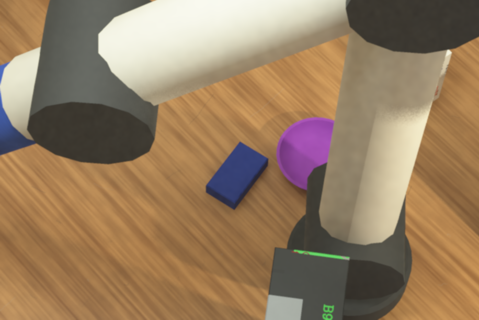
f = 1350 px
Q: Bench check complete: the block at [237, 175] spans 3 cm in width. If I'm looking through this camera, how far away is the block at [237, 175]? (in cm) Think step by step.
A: Actual size = 3.0 cm (as stated)
Edges: (222, 164), (251, 186)
Size in the image = sqrt((251 - 222)^2 + (186 - 164)^2) = 36 px
Depth = focal length * actual size / size in the image = 1350 * 3.0 / 36 = 112.5 cm
